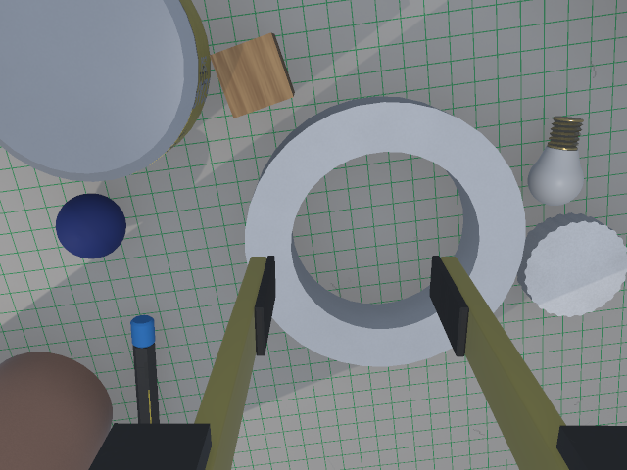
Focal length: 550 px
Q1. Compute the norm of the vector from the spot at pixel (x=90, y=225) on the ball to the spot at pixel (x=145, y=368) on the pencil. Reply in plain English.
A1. Approximately 77 millimetres.

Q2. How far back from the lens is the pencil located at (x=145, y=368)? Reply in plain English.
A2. Maybe 255 millimetres.

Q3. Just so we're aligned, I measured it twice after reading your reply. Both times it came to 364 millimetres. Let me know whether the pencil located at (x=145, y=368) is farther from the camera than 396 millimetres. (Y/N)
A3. N.

